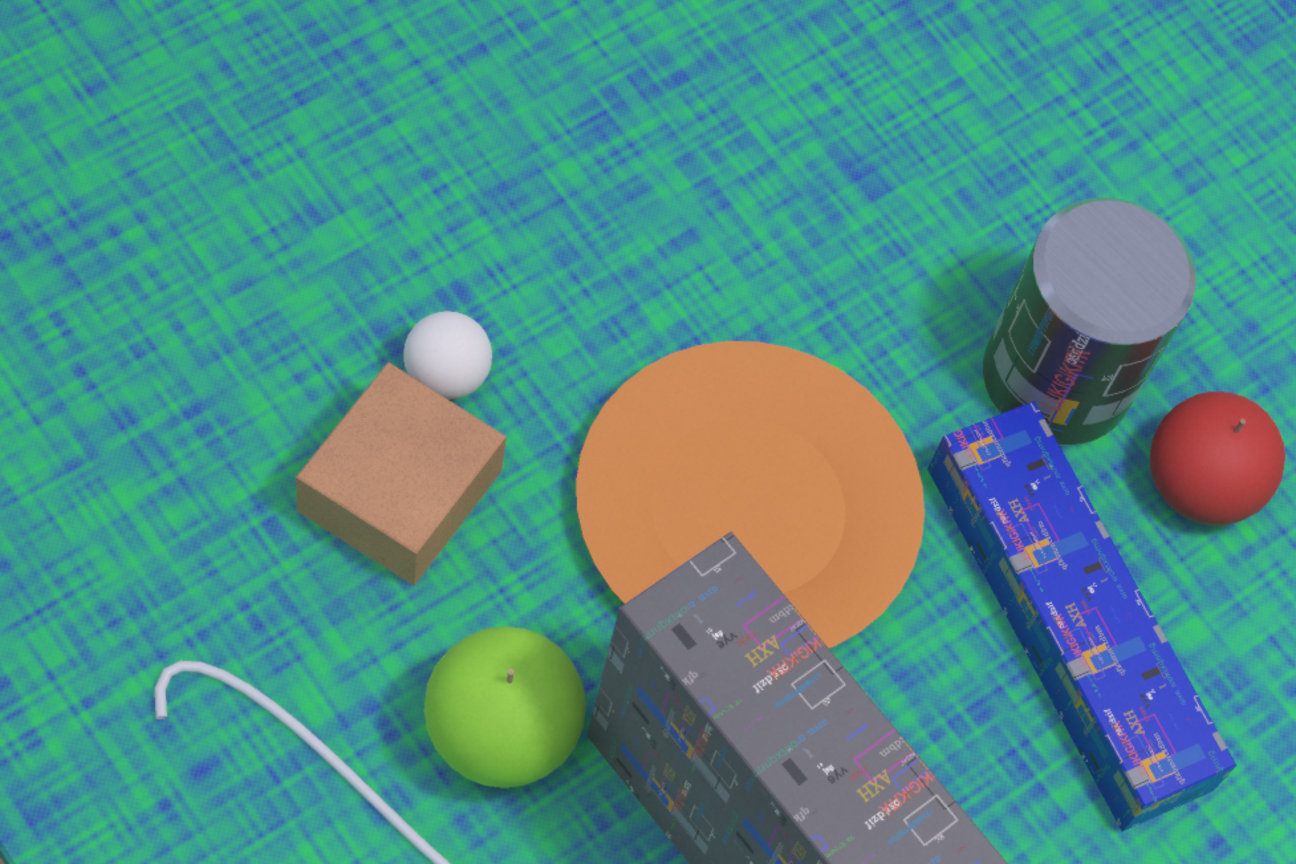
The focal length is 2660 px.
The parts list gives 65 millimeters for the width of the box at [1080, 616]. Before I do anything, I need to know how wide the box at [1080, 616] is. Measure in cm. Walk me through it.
Physical span = 6.5 cm (your figure)
There's nothing to calculate: the width is 6.5 cm.
